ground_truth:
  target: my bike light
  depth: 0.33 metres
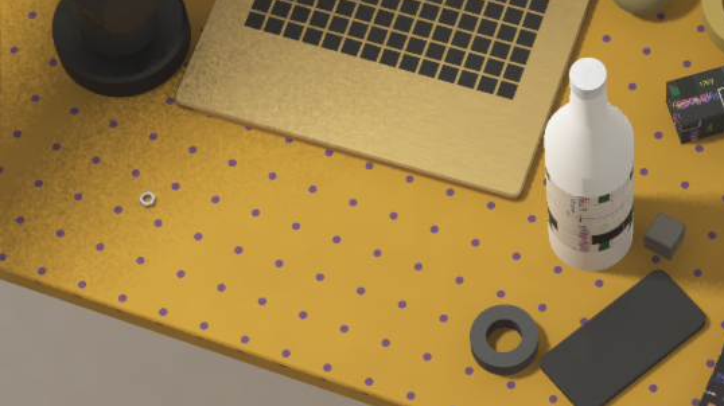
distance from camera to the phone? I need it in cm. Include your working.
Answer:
True size ≈ 6.9 cm
Opposite edges: (600, 312), (646, 371)
Size in pixels = √((646 − 600)² + (371 − 312)²) = 75 px
Focal length ≈ 2990 px
Distance = focal length × true size / size in pixels = 2990 × 6.9 / 75 = 275.1 cm
